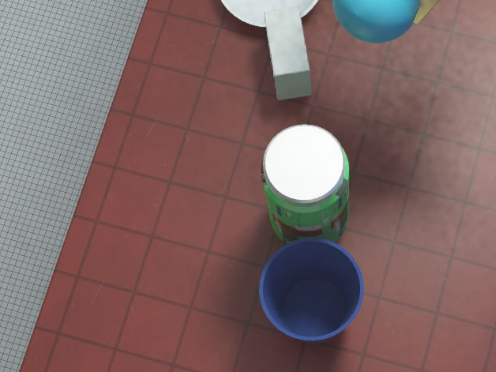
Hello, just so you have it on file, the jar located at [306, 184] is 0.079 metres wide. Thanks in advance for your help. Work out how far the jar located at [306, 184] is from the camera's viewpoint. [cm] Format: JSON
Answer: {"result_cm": 122.8}
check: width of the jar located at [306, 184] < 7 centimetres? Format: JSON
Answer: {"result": false}
